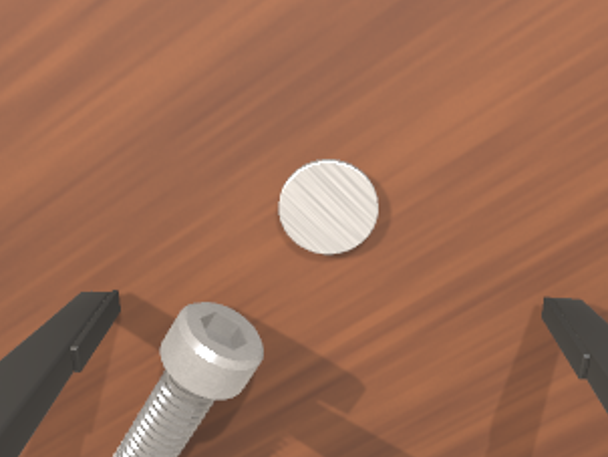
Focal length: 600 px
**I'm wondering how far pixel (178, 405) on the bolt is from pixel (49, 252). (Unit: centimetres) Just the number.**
4

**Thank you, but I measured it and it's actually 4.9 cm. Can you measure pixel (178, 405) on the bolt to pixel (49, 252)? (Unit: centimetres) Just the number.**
4.9

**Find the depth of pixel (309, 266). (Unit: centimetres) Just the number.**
15

